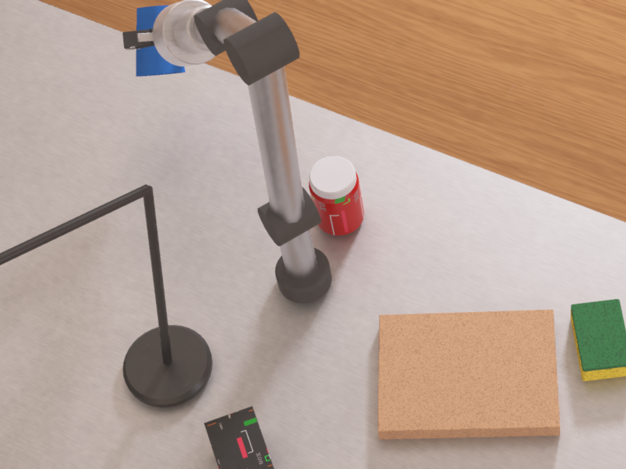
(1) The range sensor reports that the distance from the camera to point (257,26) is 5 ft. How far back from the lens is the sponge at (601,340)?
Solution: 6 ft
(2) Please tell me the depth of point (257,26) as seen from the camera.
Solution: 5 ft
